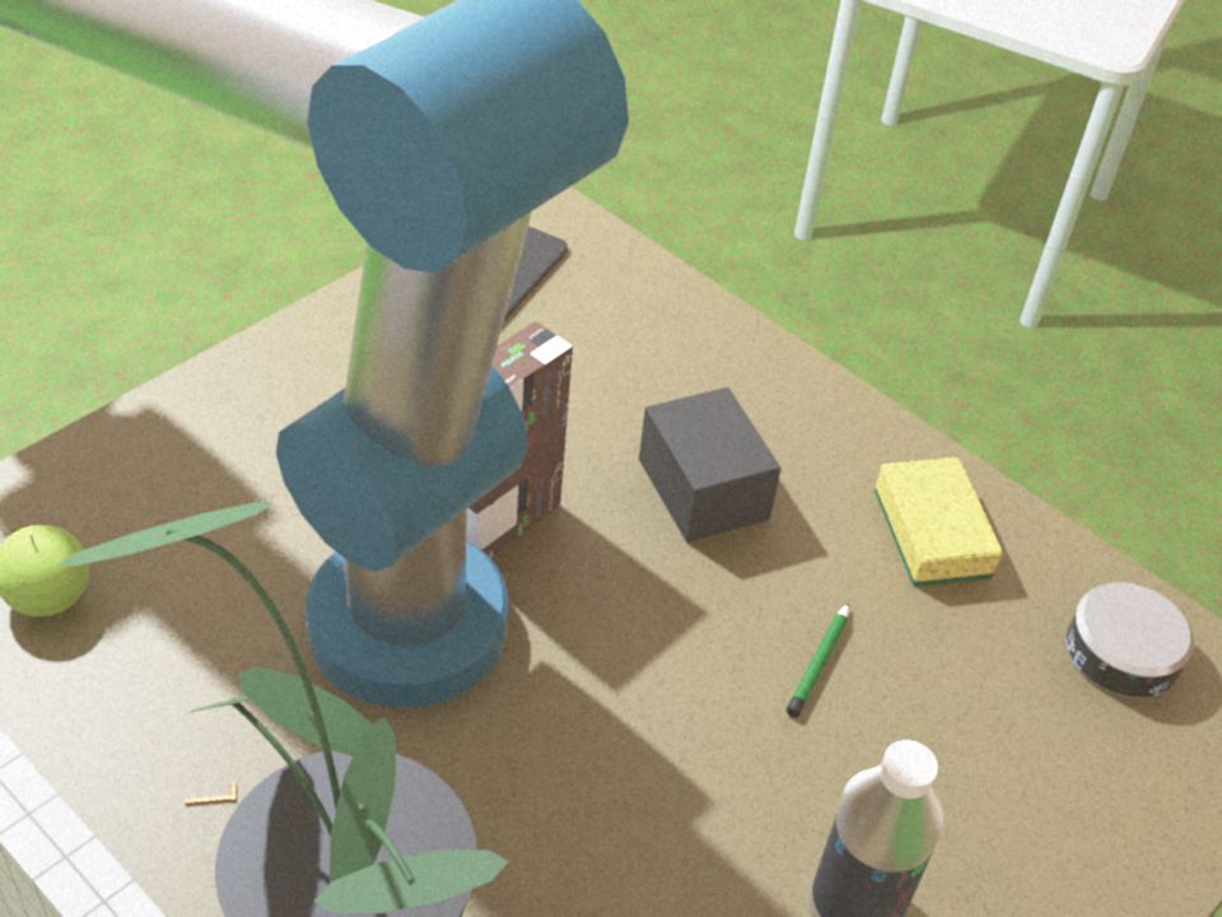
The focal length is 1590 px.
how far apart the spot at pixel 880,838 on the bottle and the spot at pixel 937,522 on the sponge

Looks like 0.356 m.

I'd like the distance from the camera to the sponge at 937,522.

I'd estimate 1.211 m.

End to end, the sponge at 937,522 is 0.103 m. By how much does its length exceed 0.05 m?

It works out to 0.053 m.

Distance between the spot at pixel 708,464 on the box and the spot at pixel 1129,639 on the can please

I get 0.326 m.

